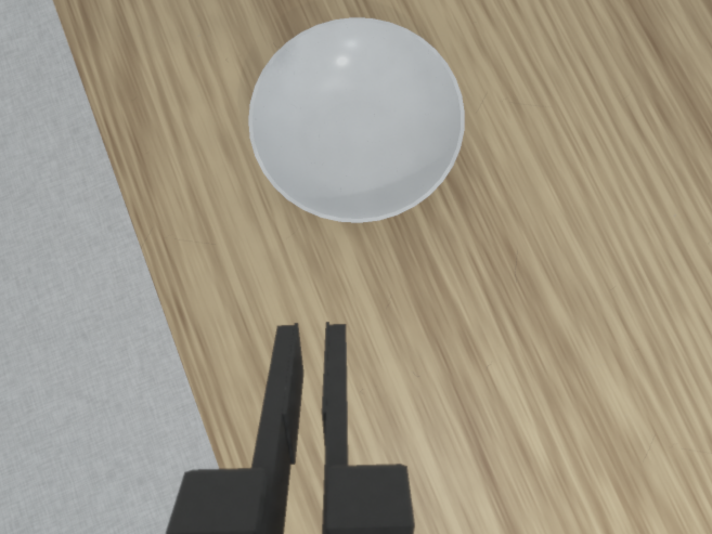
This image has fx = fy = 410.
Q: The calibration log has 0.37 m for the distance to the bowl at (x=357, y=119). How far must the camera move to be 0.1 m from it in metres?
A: 0.27 m
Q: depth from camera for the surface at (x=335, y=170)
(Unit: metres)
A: 0.364 m
